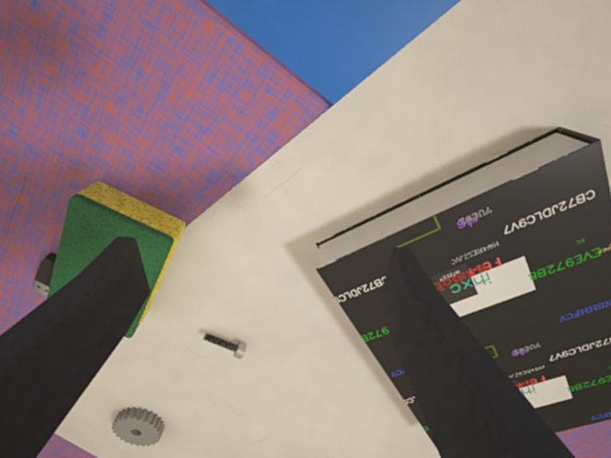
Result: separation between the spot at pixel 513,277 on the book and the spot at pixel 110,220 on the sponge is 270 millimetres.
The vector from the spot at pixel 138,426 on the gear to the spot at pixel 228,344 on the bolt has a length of 168 millimetres.
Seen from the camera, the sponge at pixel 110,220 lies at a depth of 217 millimetres.
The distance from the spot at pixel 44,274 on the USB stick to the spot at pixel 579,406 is 457 millimetres.
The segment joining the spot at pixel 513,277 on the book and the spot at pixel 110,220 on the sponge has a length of 270 millimetres.
